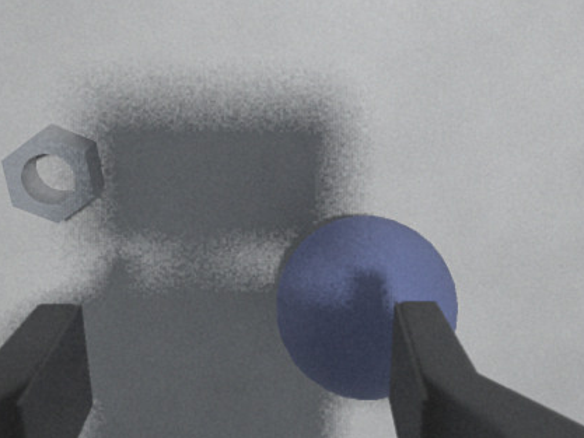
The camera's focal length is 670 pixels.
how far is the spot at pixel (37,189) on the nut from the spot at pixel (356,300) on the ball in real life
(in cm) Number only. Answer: 11
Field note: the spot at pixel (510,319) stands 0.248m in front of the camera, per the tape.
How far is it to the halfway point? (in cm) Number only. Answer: 12.4
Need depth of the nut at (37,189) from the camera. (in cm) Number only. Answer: 22
